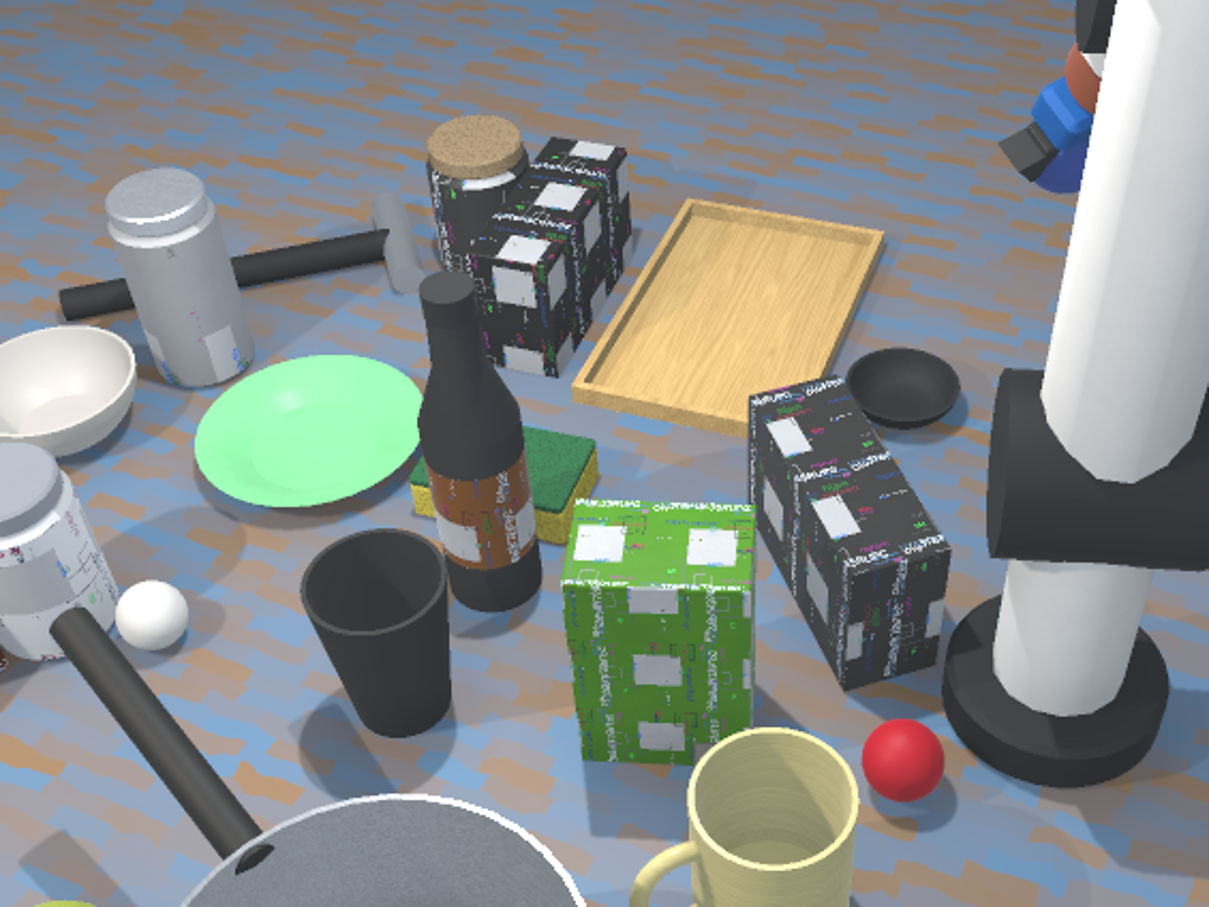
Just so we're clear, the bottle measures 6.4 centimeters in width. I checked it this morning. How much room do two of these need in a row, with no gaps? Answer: 12.8 centimeters
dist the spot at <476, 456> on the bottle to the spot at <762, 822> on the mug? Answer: about 29.6 centimeters
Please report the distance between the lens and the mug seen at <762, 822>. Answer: about 91.9 centimeters
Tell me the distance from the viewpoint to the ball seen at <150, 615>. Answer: about 103.2 centimeters
